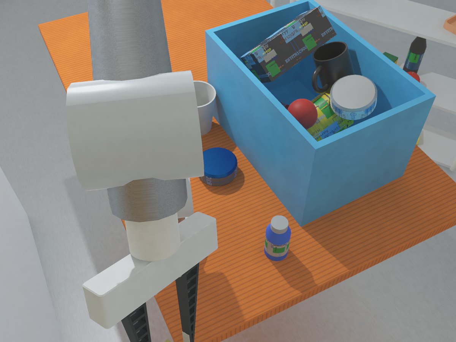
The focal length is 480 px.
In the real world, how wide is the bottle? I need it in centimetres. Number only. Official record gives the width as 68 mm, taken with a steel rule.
6.8
